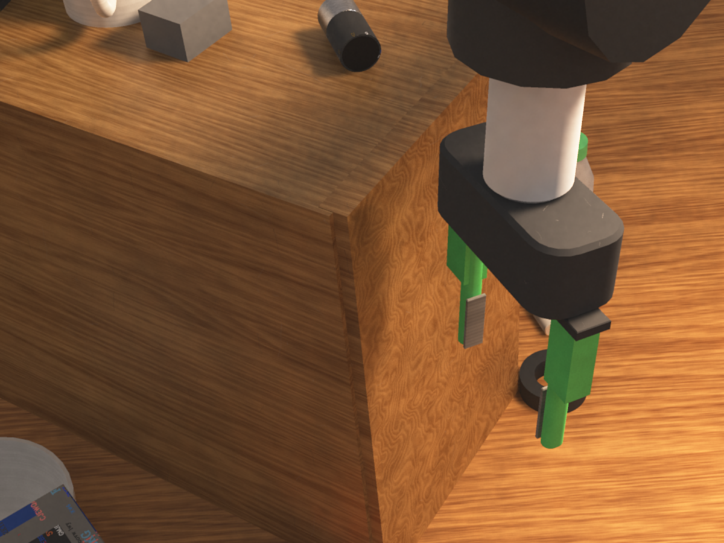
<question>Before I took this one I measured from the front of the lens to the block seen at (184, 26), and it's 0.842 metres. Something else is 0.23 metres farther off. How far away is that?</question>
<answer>1.072 metres</answer>
